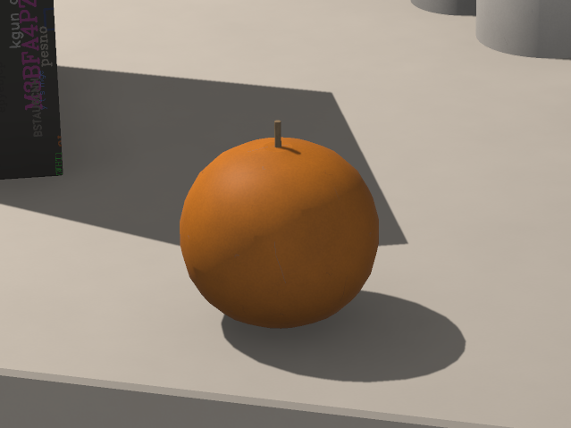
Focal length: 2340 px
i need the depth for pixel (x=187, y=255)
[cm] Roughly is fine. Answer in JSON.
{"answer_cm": 88}
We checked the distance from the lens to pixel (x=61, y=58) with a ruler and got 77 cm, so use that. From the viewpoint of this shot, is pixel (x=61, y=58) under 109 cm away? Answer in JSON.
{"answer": true}
